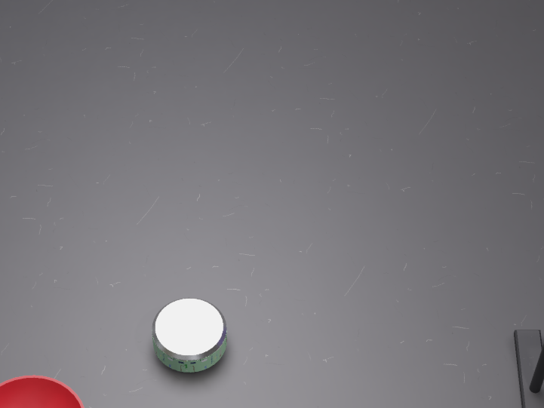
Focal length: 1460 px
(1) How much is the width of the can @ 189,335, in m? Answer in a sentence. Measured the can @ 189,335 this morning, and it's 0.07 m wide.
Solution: The width across the can @ 189,335 works out to 0.07 m.
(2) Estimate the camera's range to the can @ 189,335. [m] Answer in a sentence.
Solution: The camera sees the can @ 189,335 at a depth of 1.38 m.
